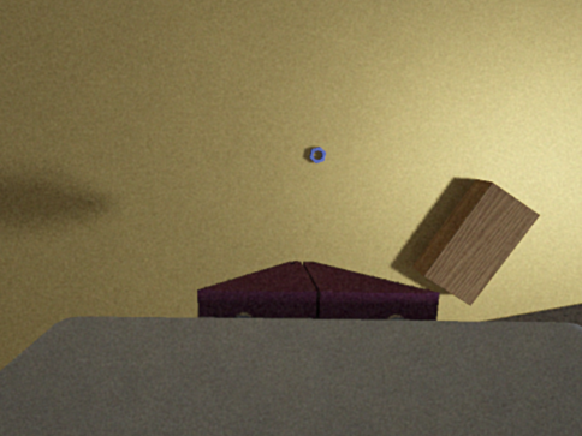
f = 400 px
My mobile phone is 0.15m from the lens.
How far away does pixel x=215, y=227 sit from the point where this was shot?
It's 0.272m away.
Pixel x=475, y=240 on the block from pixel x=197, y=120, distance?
About 0.198m.
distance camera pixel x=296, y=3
Approximately 0.247m.
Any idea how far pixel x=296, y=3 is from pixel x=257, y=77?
It's about 0.05m.
